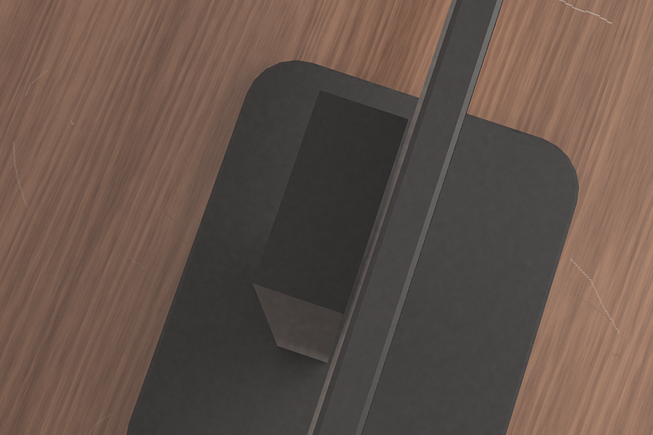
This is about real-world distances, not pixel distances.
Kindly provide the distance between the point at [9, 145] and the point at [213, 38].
approx. 11.4 cm

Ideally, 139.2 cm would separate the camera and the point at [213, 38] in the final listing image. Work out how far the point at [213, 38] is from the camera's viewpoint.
approx. 62.7 cm

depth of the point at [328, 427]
approx. 21.6 cm

